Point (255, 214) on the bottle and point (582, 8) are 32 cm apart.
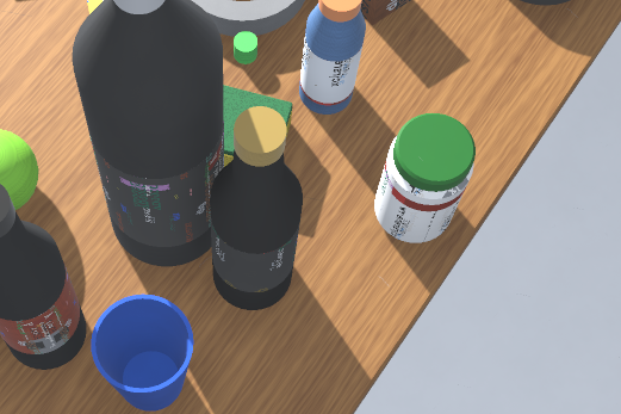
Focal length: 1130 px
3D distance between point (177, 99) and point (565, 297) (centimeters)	104.2
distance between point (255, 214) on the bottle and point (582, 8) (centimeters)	32
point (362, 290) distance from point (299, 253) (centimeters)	4.3
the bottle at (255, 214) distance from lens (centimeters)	54.4
